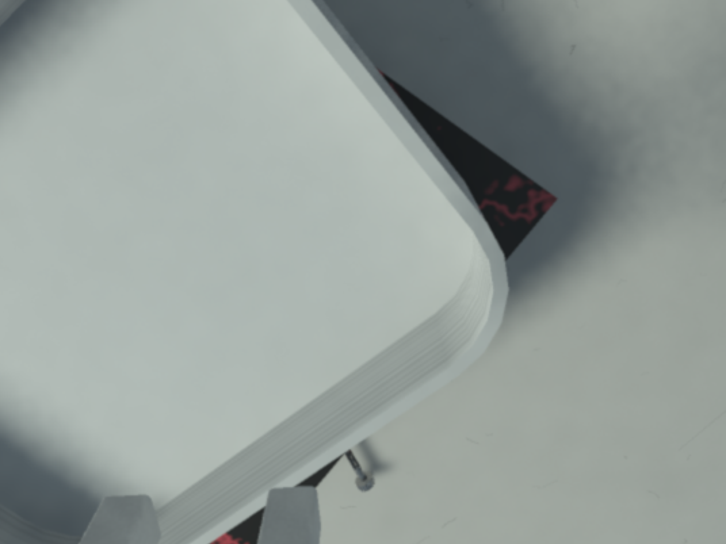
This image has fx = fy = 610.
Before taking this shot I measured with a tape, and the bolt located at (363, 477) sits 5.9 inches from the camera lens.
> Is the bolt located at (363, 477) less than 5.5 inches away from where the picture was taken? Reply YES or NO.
NO
